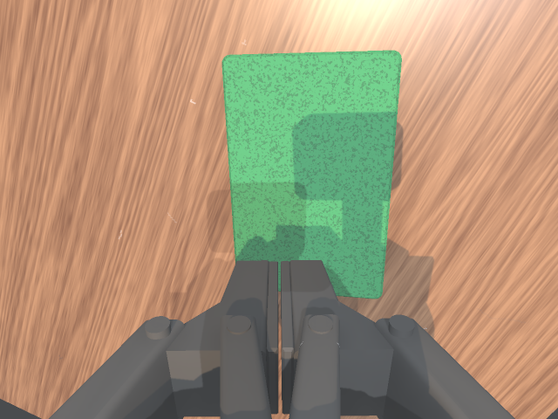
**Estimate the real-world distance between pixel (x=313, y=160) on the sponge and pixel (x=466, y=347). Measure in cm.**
approx. 13.4 cm

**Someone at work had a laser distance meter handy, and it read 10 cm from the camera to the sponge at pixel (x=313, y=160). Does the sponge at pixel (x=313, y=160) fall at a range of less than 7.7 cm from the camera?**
no

